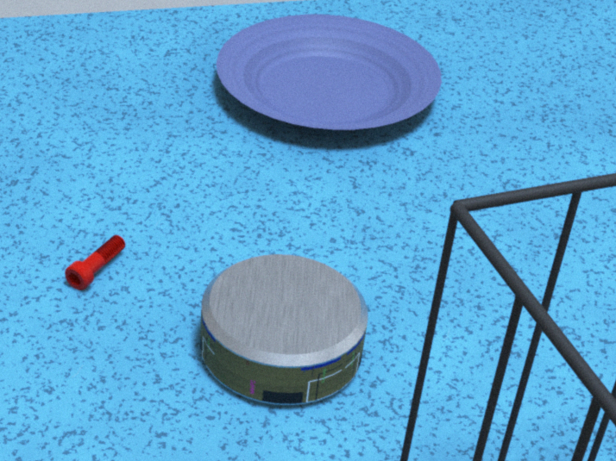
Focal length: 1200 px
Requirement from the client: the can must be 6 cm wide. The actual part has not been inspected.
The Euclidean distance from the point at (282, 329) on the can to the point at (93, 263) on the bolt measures 13 cm.
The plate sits 85 cm from the camera.
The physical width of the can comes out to 8 cm.
